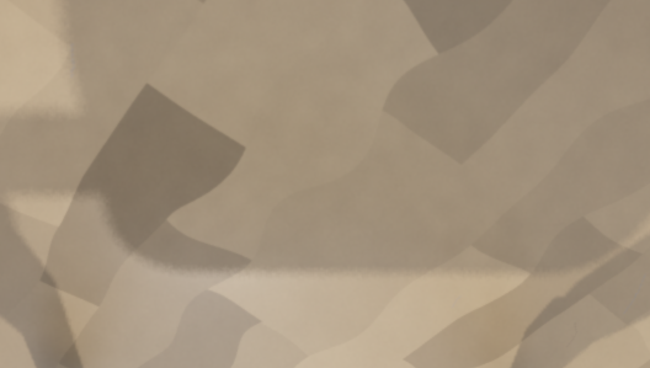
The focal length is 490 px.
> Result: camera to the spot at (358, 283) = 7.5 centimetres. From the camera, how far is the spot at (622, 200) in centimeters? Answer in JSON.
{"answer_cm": 7}
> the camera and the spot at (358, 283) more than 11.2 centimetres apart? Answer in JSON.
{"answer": false}
